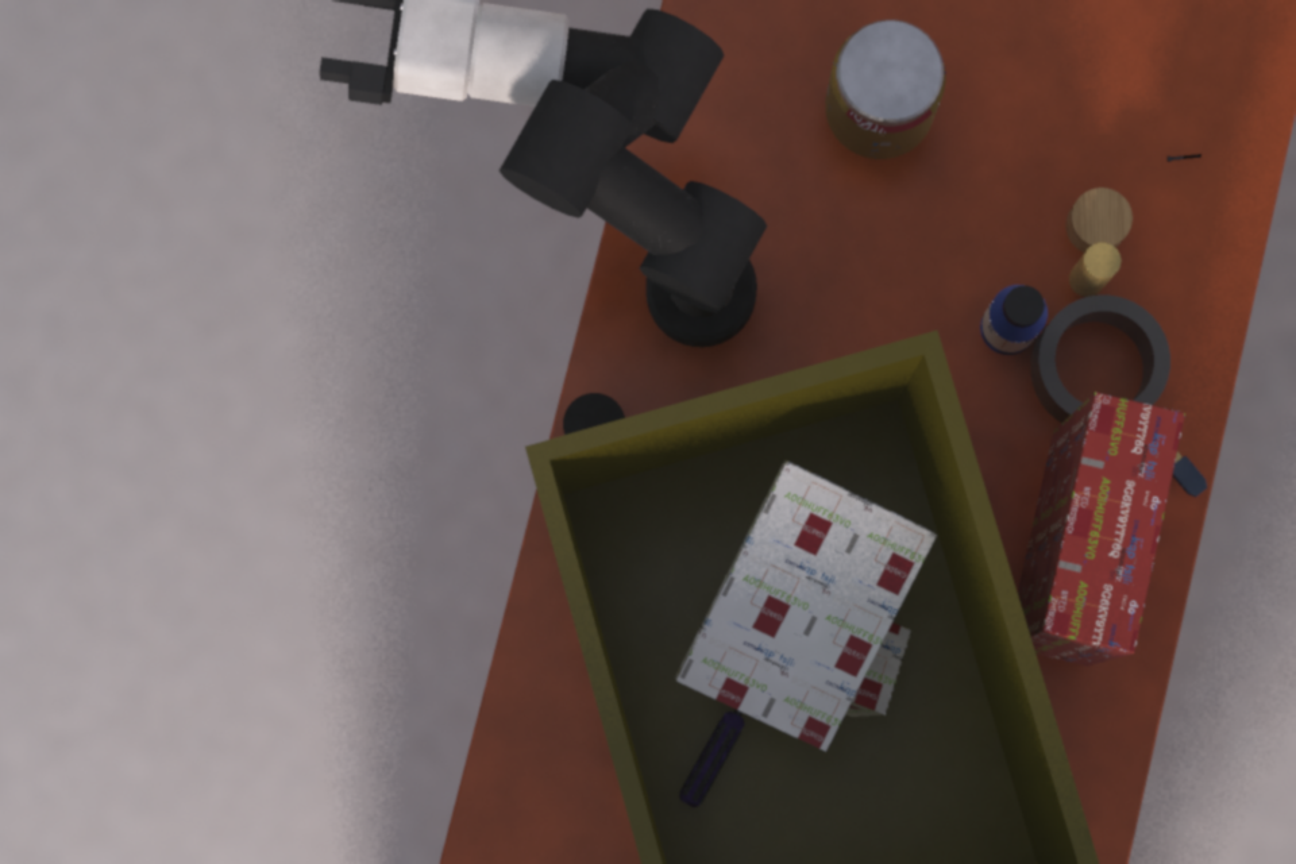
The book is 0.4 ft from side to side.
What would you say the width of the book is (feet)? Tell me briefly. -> 0.4 ft
